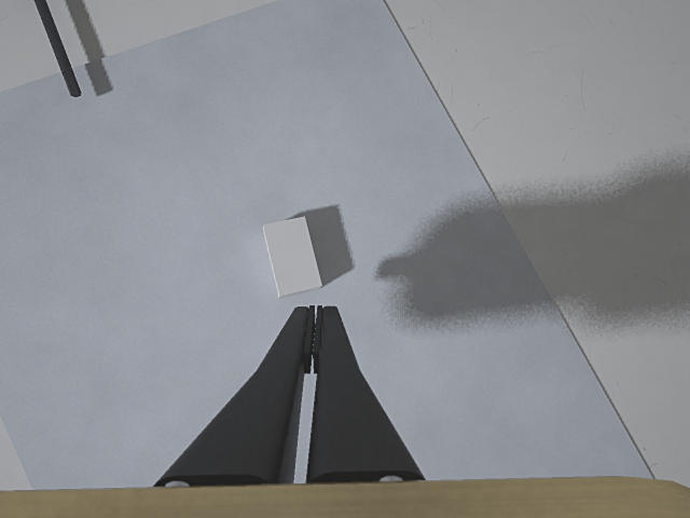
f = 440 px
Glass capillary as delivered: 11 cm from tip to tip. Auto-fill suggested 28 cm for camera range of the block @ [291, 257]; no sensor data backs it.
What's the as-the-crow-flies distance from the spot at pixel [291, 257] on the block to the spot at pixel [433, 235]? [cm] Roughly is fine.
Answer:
7 cm
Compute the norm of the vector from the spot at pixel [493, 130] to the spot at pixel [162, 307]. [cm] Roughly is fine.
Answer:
18 cm
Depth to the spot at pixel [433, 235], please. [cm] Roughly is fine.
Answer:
21 cm
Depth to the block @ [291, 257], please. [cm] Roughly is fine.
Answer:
18 cm
